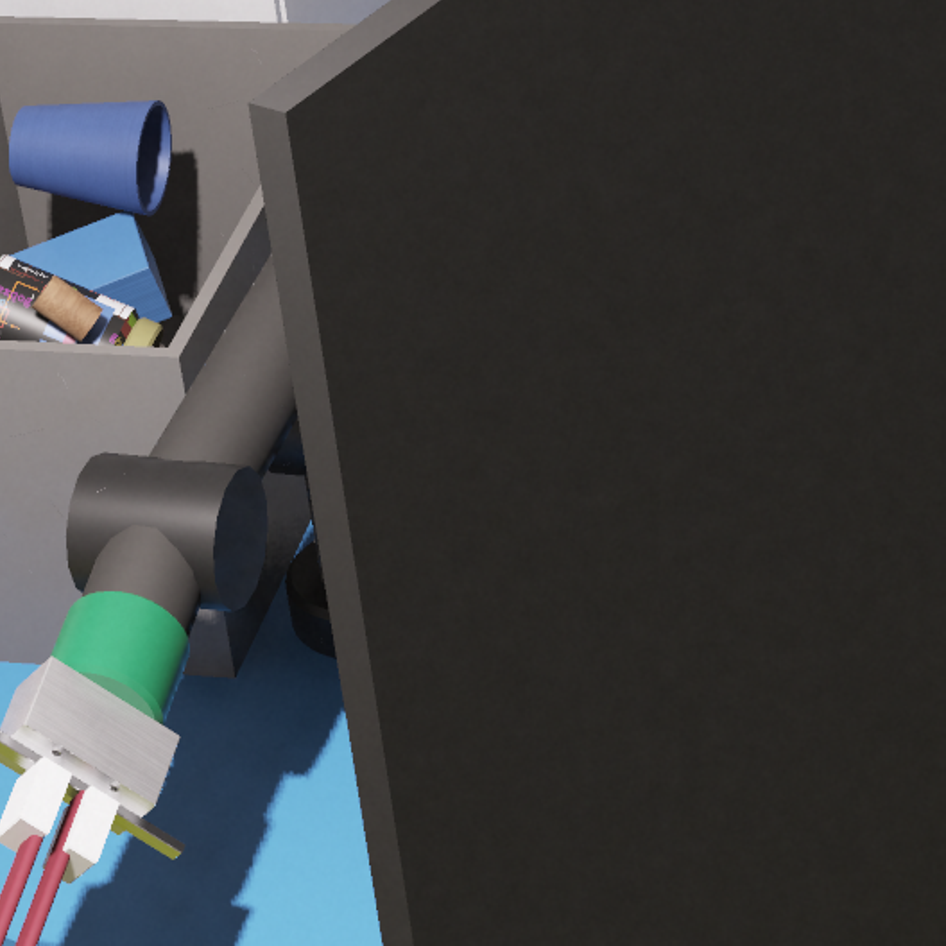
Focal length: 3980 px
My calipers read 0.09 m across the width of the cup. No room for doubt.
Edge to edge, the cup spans 0.09 m.
